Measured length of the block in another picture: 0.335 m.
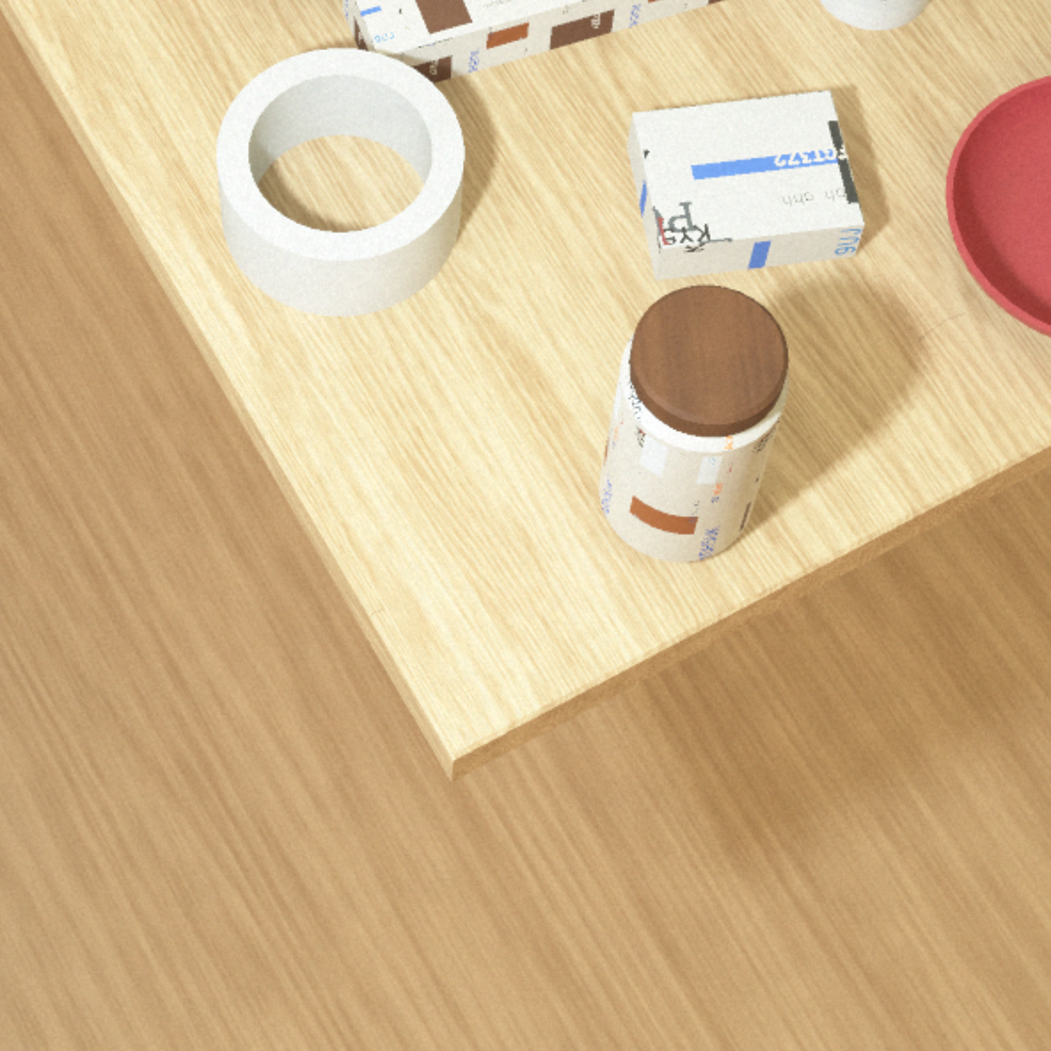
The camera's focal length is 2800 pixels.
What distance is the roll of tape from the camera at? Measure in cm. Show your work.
Physical size ~ 9.9 cm
Opposite edges: (219, 181), (462, 181)
Apparent size = 462 - 219 = 243 px
Depth = focal length * physical size / apparent size = 2800 * 9.9 / 243 = 114.1 cm
